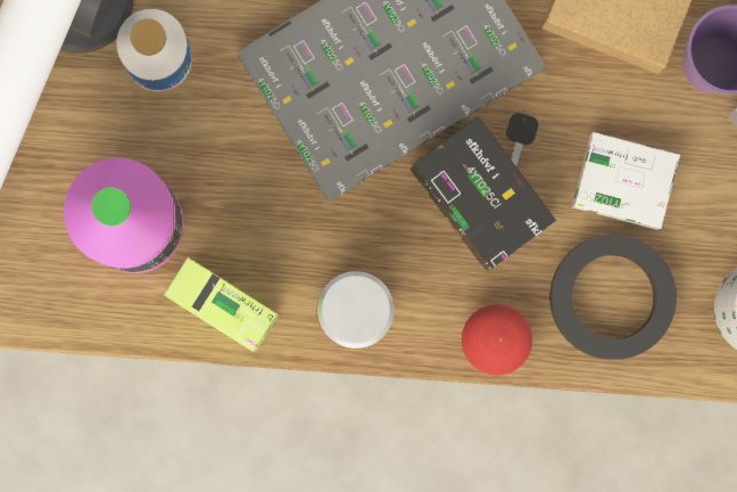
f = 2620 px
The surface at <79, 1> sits 218 cm from the camera.
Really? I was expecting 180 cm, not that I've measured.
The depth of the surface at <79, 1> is 218 cm.
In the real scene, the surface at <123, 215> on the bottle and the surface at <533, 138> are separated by 47 cm, point to point.
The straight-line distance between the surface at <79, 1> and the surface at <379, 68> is 31 cm.
